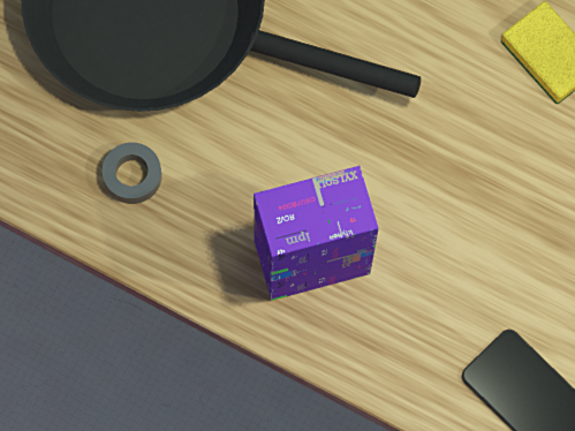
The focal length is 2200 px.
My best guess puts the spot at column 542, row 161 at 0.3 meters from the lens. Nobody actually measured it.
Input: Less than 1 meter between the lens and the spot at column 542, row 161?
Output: No.
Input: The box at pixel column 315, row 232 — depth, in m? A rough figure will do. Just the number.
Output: 2
